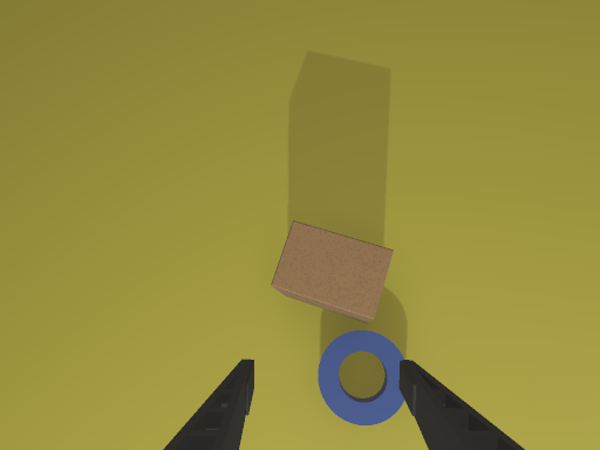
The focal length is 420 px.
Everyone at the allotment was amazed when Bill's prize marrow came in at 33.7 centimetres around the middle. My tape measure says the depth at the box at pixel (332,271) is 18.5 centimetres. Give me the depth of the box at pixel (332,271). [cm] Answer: 18.5
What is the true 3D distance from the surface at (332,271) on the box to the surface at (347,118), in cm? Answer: 12.1
